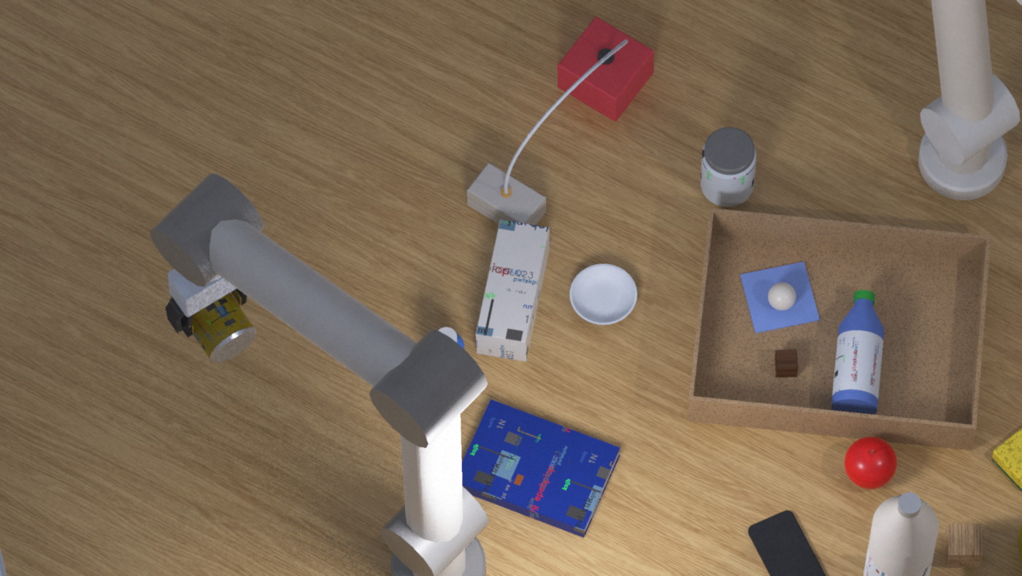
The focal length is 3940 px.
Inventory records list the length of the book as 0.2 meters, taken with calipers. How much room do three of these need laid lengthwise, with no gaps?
0.6 meters

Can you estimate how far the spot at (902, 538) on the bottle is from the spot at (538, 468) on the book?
0.6 meters

